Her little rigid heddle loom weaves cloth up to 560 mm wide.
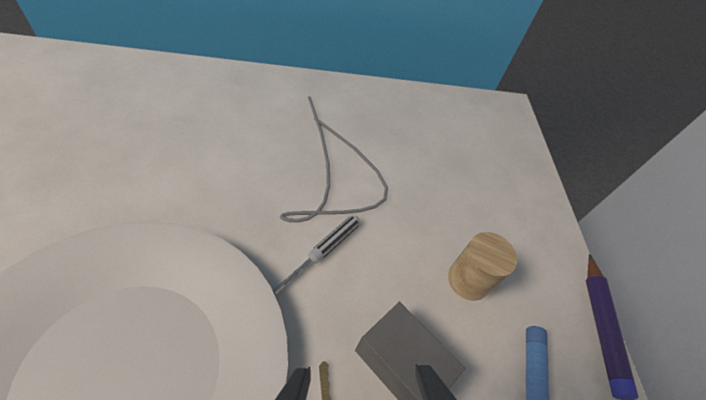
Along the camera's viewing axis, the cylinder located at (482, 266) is 302 mm out.
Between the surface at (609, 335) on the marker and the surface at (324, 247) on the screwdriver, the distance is 252 mm.
